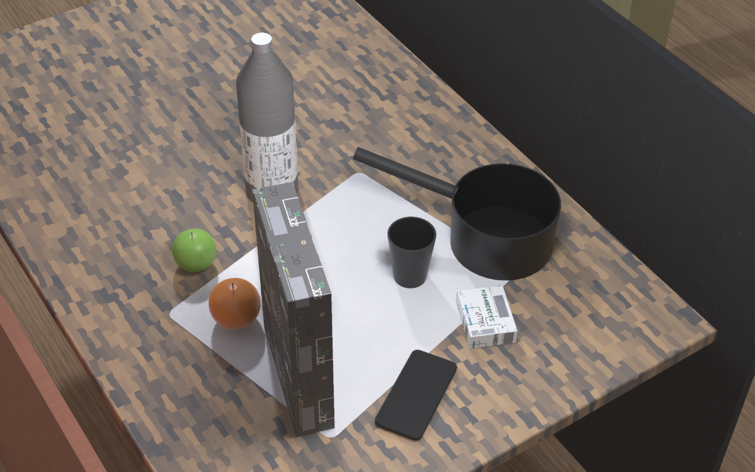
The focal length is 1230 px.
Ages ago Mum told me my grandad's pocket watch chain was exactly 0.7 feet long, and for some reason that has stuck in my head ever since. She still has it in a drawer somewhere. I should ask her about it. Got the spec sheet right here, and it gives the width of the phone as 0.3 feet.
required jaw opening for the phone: 0.3 feet
